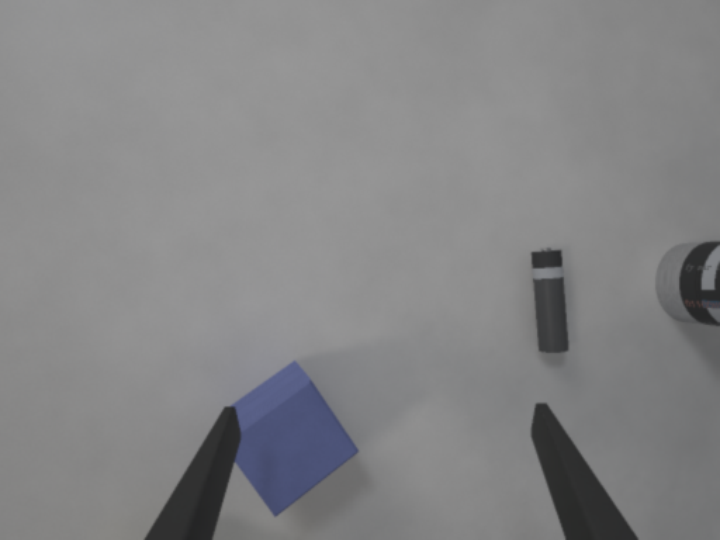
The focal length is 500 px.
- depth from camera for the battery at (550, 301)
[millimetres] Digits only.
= 243
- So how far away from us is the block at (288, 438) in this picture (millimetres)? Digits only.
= 181
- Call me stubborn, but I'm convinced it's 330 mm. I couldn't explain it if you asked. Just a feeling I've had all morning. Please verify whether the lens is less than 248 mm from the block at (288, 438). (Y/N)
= Y
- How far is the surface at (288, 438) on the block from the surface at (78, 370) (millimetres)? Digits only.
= 91
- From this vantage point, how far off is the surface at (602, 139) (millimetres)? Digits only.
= 267
